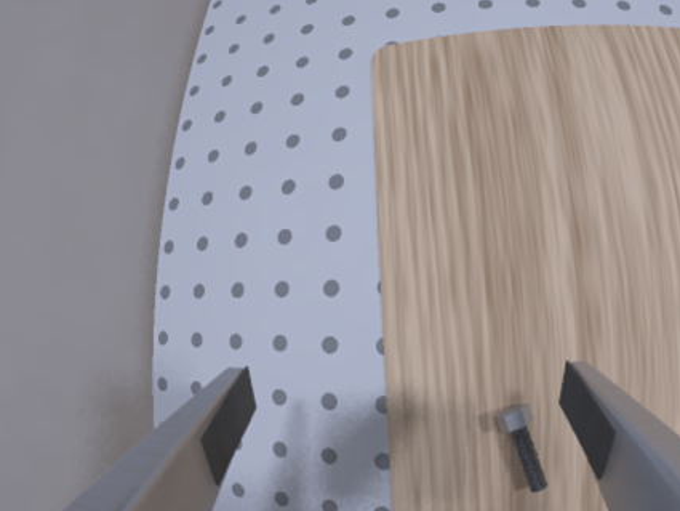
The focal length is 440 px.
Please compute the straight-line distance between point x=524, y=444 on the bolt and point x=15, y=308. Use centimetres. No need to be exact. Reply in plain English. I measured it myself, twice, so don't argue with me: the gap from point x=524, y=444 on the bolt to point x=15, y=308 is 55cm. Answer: You said it's 55cm.
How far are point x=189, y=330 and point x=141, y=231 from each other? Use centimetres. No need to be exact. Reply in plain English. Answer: 48cm
